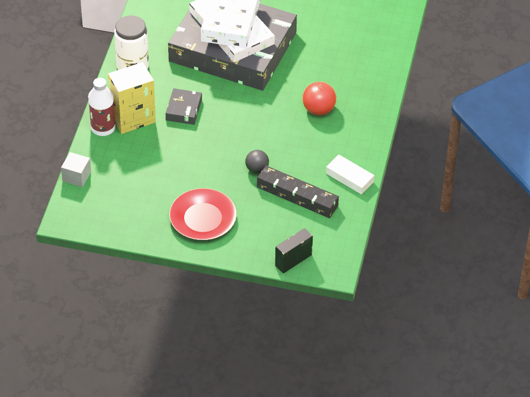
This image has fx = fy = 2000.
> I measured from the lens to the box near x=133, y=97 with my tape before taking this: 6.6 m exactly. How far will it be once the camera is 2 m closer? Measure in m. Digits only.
4.6
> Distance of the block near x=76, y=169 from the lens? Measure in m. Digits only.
6.51
